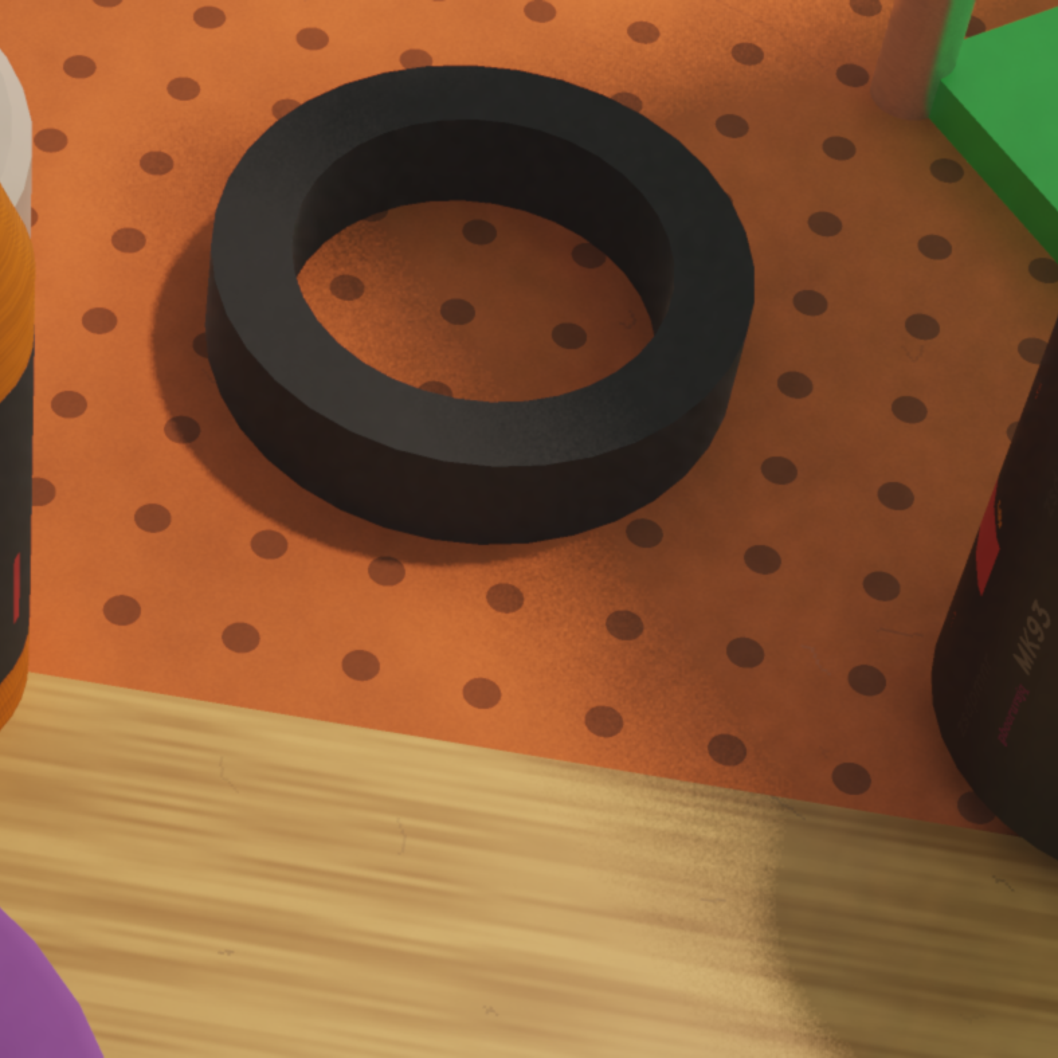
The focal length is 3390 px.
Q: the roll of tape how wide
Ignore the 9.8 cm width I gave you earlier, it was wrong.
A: Something like 10.6 cm.
